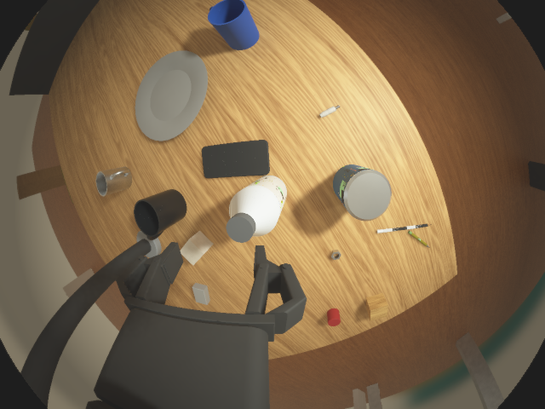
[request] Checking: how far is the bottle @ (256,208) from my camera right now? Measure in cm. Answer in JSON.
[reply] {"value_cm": 21.8}
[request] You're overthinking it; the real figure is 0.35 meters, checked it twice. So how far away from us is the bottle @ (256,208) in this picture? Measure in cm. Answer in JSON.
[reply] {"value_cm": 35}
